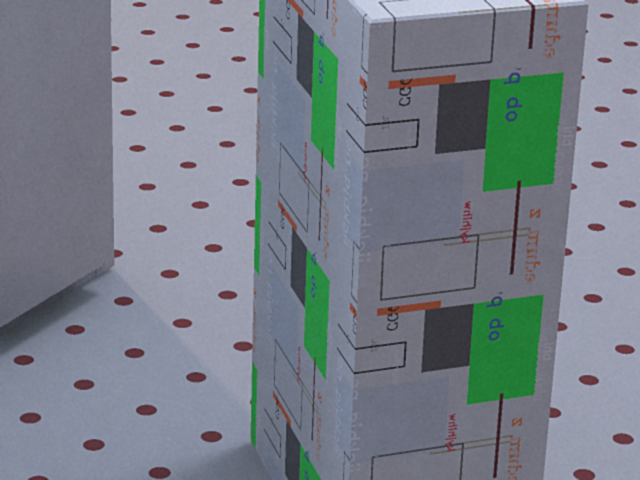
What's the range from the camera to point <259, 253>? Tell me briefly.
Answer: Around 25.7 inches.
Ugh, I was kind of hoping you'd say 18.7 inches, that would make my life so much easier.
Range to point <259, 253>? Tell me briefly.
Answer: It's roughly 25.7 inches from the lens.
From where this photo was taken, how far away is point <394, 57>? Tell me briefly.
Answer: 21 inches or so.
